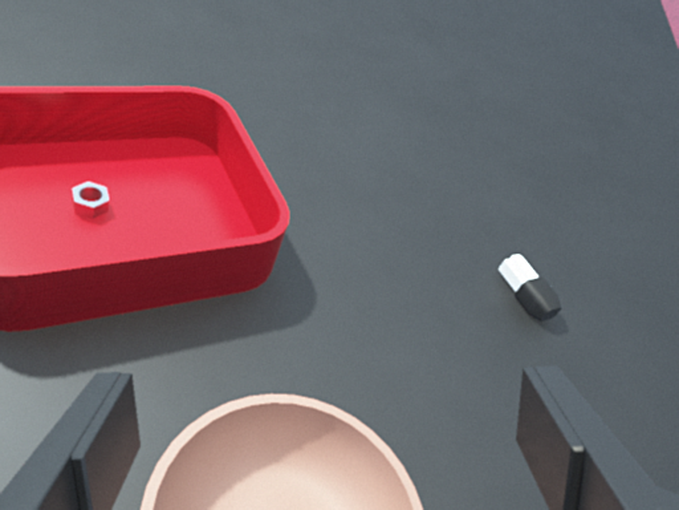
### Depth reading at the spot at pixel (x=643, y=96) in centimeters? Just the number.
52.6

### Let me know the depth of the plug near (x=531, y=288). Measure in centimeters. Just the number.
29.4

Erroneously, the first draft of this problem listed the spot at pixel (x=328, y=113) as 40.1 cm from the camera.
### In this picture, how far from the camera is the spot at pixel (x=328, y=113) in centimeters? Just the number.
36.5

